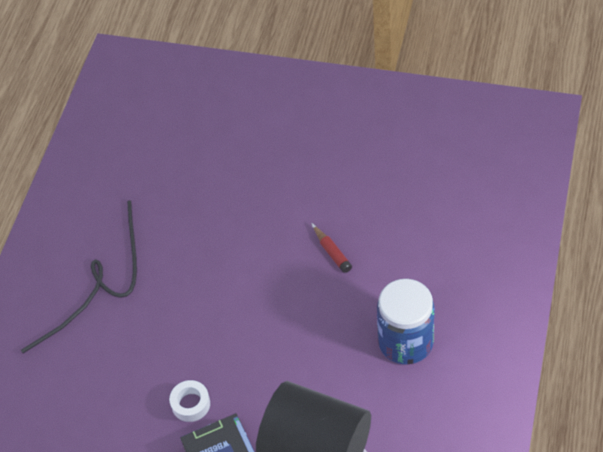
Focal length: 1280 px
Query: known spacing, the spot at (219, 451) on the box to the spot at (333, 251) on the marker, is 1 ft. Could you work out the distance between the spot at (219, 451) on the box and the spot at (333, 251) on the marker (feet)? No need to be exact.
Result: 1 ft.
